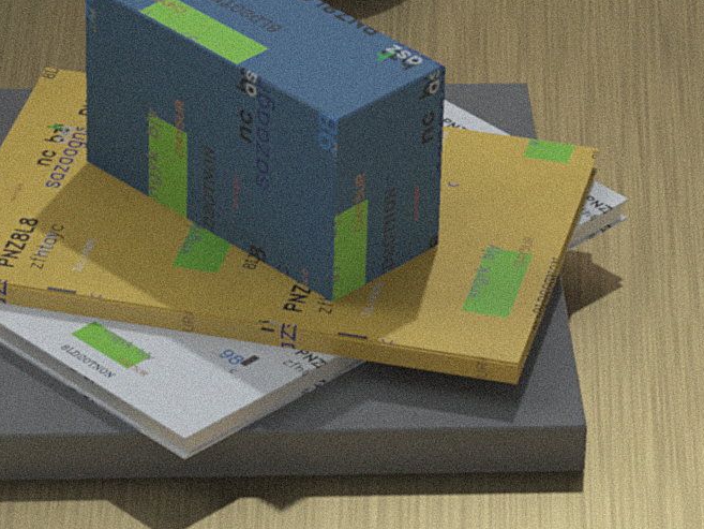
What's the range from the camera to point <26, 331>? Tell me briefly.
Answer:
Roughly 1.94 m from the viewpoint.
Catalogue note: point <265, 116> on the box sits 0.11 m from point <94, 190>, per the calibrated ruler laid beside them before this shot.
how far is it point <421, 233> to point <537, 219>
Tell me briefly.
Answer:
I get 0.06 m.
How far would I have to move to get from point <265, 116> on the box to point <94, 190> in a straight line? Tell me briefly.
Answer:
I get 0.11 m.
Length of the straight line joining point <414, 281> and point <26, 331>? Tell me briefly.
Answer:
It comes to 0.15 m.
